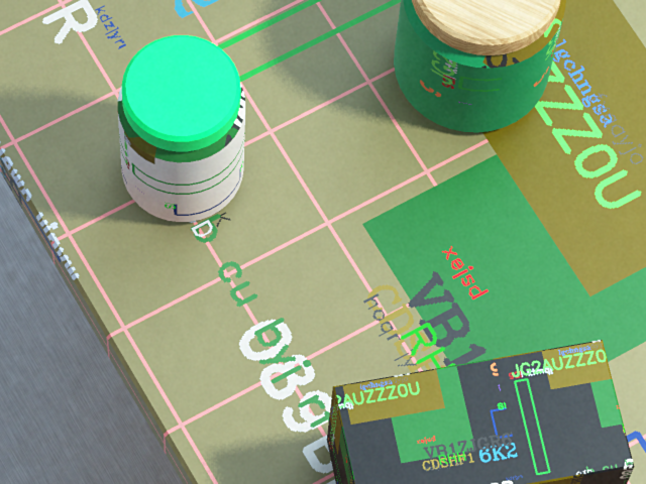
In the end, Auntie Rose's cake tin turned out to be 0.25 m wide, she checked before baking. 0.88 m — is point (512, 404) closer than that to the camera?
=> No
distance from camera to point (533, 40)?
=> 1.39 m
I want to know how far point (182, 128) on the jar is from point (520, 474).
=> 0.23 m
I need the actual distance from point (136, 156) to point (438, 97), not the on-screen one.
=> 0.16 m
